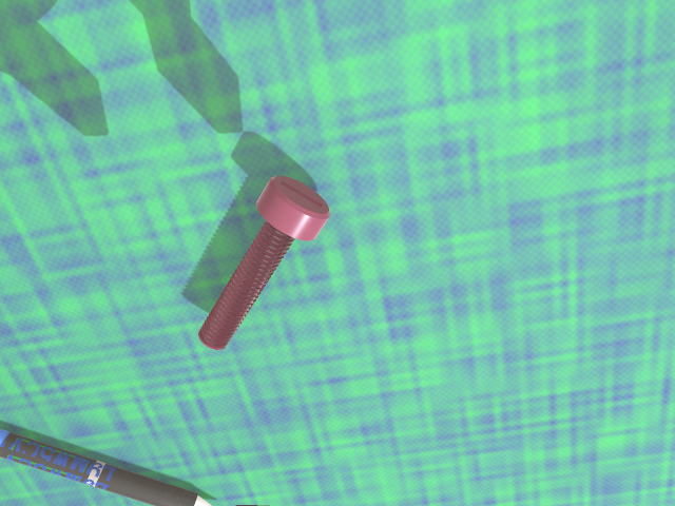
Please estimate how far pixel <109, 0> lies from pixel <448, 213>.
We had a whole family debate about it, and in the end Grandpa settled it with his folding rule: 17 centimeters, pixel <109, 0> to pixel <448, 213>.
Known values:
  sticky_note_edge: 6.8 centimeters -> 17 centimeters
